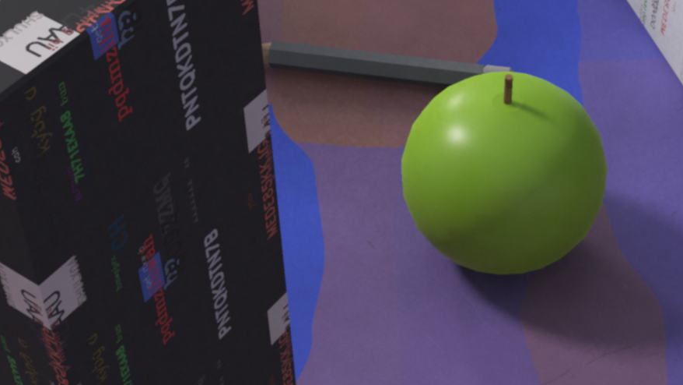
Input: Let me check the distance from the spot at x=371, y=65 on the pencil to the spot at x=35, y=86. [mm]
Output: Close to 299 mm.
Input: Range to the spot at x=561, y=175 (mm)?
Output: 435 mm.
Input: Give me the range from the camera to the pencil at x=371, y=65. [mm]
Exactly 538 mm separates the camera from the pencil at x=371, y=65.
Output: I'll go with the given 538 mm.
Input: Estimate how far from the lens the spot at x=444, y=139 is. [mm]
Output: The depth is 441 mm.
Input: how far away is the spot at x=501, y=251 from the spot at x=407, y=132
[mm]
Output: Straight line: 94 mm.
